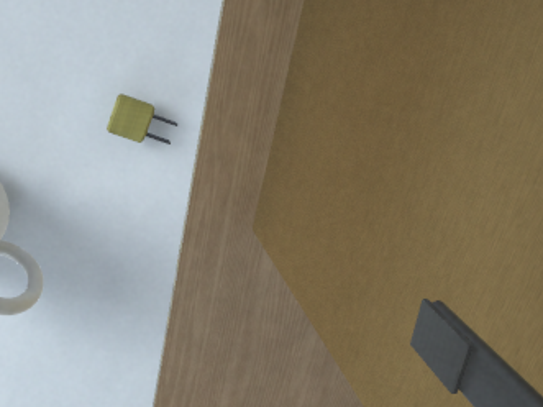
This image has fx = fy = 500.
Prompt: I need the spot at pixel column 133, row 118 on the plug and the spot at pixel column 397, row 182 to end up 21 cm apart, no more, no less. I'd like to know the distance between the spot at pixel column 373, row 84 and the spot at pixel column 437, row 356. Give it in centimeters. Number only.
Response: 81.7

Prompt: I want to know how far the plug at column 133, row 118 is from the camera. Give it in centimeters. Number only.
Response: 30.1

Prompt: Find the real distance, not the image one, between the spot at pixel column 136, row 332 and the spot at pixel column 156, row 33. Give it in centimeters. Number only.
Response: 22.3

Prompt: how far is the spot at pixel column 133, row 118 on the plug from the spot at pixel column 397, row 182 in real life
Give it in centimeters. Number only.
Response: 55.4

